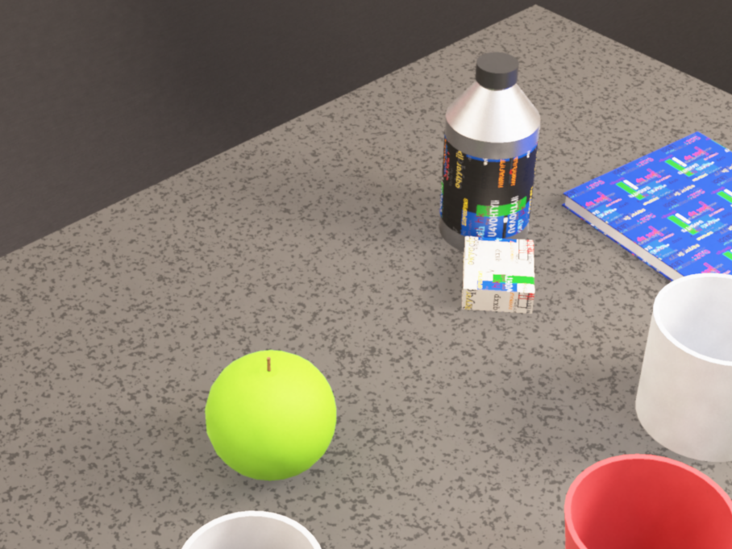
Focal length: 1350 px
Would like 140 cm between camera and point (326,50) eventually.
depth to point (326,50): 293.1 cm
